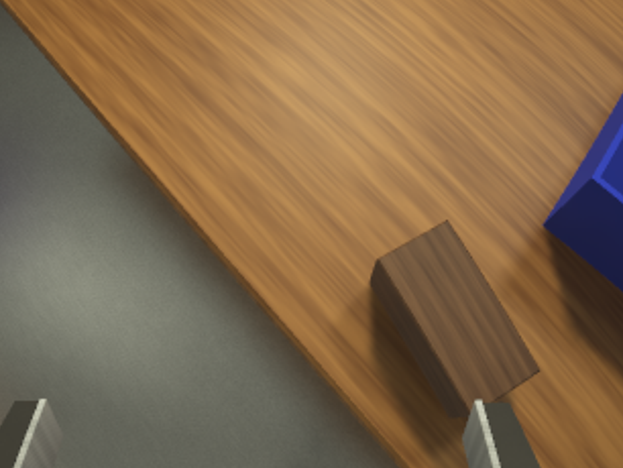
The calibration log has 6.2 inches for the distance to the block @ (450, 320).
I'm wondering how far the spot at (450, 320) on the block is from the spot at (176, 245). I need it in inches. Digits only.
24.8

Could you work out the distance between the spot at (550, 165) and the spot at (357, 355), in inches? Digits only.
4.2

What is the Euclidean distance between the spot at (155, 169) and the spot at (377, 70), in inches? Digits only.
3.8

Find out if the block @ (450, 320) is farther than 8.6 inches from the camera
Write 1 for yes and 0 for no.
0

